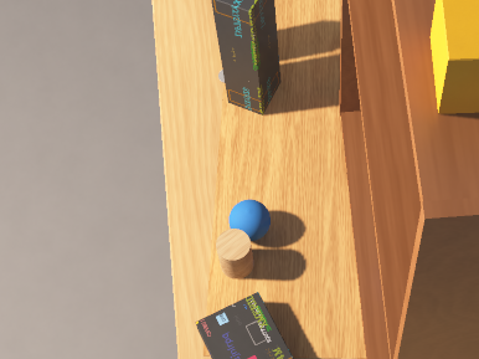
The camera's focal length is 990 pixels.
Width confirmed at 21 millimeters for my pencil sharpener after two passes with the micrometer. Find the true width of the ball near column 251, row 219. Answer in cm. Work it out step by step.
Depth ≈ 100.5 cm
Edge pixels: (233, 207), (268, 229)
Size in pixels = √((268 - 233)² + (229 - 207)²) = 41 px
Actual size = depth · size in pixels / focal length = 100.5 · 41 / 990 = 4.2 cm
